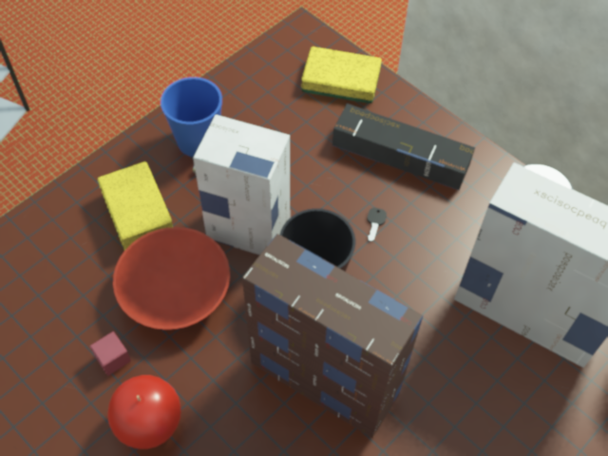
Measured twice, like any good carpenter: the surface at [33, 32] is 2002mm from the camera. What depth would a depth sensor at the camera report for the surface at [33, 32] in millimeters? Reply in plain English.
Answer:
Depth: 2002mm.
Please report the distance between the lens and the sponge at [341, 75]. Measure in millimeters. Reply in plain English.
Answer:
1081mm.
